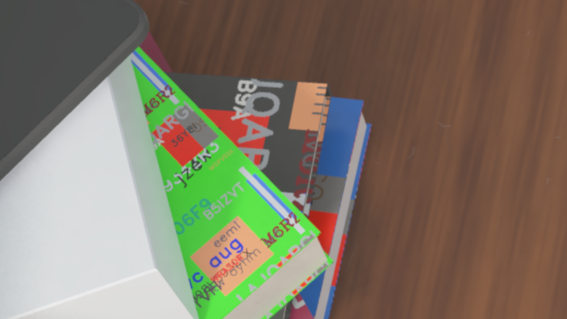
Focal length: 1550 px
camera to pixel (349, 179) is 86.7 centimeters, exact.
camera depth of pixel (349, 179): 86.7 centimeters
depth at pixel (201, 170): 78 centimeters
